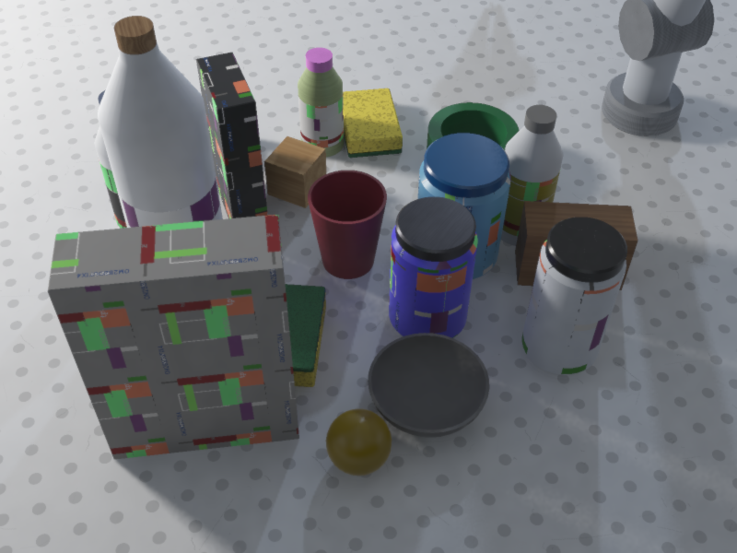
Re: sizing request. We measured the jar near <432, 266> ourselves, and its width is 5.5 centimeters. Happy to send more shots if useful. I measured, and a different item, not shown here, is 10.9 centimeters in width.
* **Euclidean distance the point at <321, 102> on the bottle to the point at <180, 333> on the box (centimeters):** 30.8
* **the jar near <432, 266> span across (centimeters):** 5.5
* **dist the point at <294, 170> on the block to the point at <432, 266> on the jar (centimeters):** 18.5
